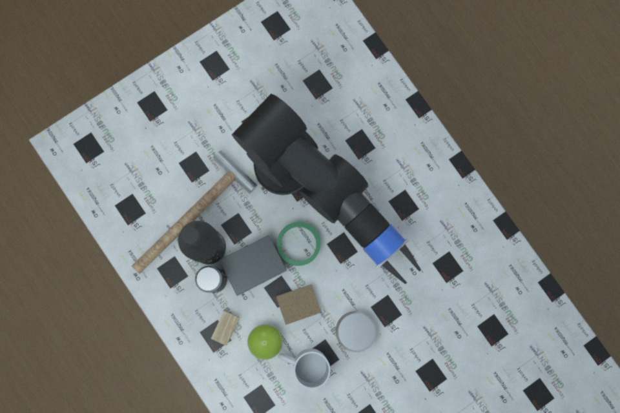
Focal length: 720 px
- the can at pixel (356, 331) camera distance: 1.52 m
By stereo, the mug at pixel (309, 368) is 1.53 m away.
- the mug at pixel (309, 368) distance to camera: 1.53 m
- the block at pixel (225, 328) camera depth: 1.51 m
